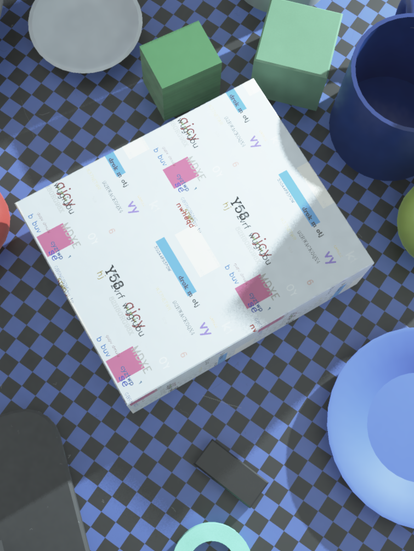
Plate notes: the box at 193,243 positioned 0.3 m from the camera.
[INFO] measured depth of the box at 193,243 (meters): 0.3
